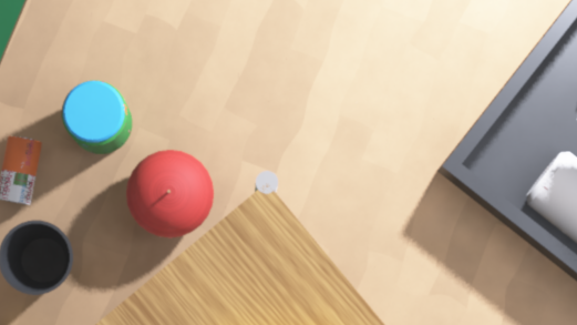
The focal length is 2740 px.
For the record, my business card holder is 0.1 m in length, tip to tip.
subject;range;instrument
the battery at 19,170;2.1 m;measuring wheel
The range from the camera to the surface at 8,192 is 2.1 m.
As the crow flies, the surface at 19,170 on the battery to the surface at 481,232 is 0.4 m.
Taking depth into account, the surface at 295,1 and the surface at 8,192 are 0.3 m apart.
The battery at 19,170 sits 2.1 m from the camera.
